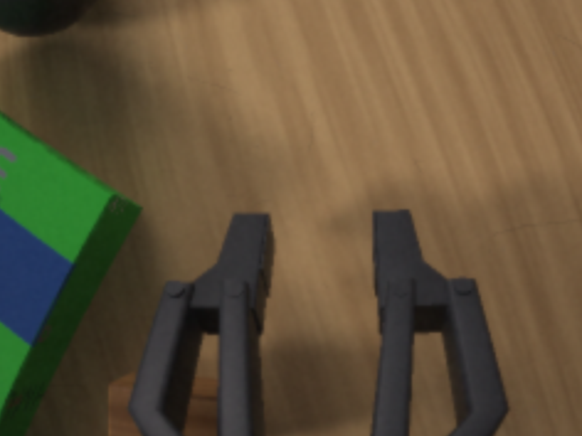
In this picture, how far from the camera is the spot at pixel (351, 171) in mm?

175 millimetres.

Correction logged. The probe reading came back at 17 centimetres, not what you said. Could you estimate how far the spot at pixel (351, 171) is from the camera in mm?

170 millimetres.

